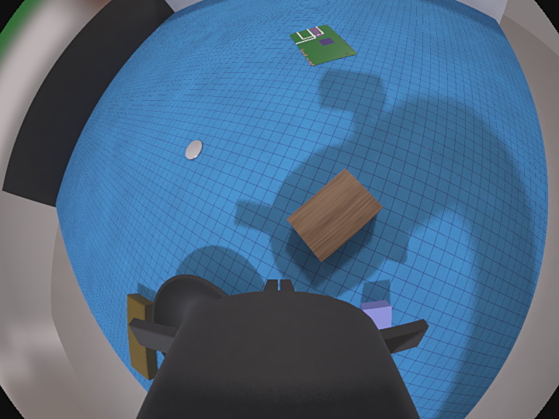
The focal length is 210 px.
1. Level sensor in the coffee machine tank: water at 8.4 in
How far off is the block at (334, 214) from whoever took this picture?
4.7 in
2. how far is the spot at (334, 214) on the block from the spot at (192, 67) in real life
12.1 in
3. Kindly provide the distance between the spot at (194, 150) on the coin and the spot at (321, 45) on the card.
7.3 in
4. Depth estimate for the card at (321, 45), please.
7.1 in
